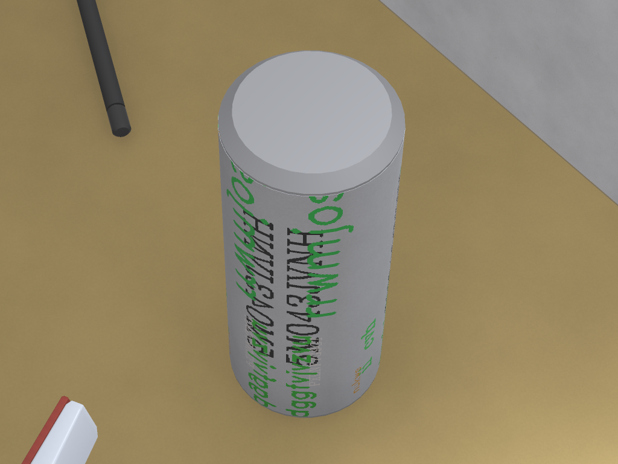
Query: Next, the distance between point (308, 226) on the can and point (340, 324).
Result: Roughly 5.6 cm in a straight line.
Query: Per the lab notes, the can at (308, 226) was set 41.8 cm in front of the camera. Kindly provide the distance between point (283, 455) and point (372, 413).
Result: I get 3.5 cm.
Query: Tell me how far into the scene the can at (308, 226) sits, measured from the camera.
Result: 41.8 cm, going by the figure you gave.
